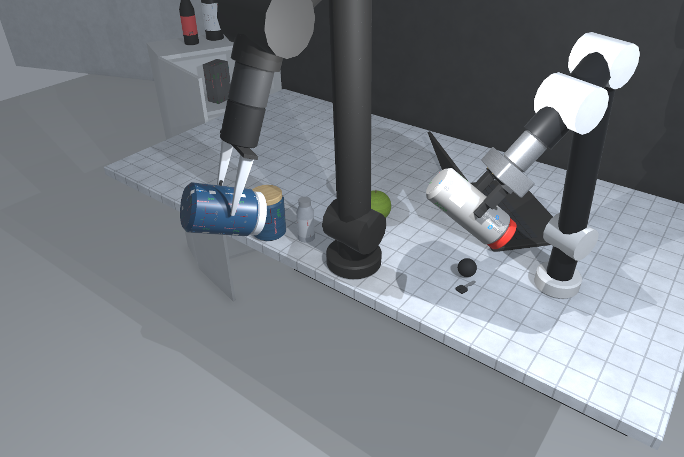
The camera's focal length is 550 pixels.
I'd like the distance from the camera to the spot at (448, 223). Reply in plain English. The camera sees the spot at (448, 223) at a depth of 142 cm.
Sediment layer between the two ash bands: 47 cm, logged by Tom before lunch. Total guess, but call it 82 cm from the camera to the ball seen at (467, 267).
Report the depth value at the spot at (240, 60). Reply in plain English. The z-distance from the camera to the spot at (240, 60) is 80 cm.
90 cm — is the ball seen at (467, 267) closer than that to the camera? No
